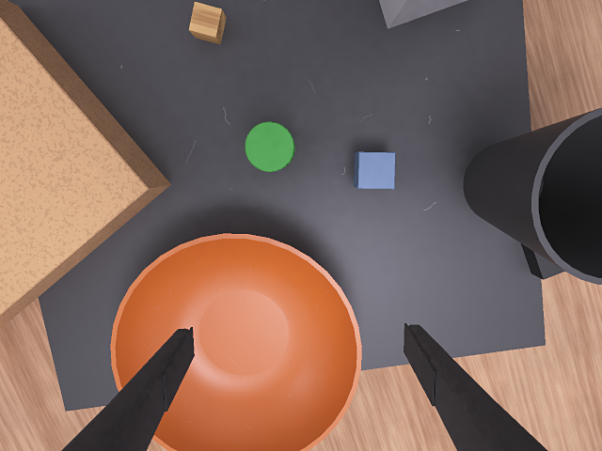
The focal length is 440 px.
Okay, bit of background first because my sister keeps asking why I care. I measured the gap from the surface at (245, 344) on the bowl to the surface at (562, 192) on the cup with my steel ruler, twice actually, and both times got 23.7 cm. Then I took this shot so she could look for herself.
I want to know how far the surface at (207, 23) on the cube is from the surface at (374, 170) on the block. approximately 13.9 cm
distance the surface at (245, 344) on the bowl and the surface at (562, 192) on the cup 23.7 cm
